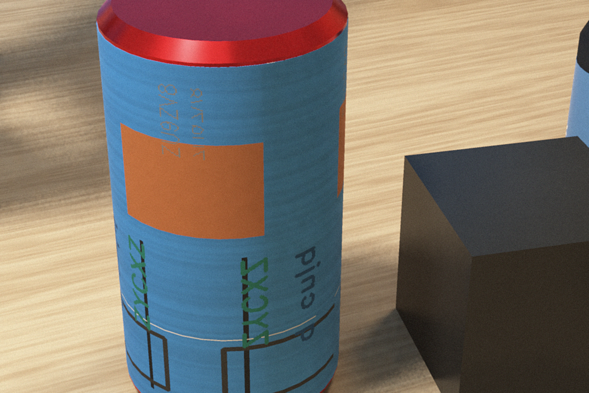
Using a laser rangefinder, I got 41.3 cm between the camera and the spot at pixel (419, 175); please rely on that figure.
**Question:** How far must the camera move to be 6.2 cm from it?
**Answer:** 35.1 cm

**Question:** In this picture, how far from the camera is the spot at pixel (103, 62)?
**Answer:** around 35.1 cm

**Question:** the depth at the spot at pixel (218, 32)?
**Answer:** around 33.3 cm

